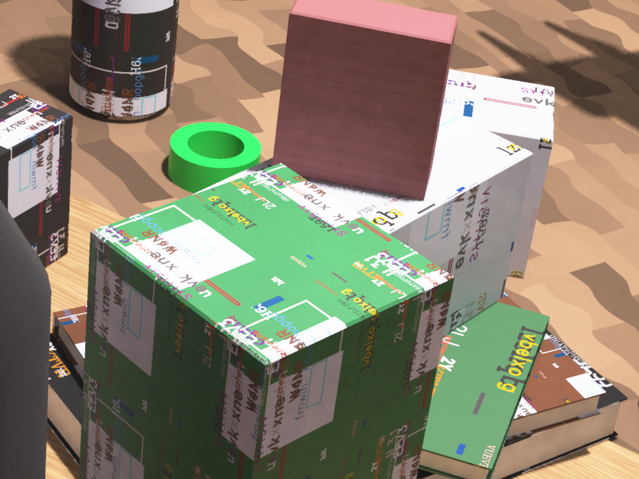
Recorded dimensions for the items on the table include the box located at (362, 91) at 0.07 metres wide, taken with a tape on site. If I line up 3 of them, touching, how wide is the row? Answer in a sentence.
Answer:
That comes to 0.21 metres.
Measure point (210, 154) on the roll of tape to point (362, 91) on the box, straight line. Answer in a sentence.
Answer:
It comes to 0.31 metres.
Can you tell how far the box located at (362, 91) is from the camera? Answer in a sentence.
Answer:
That's 0.69 metres.
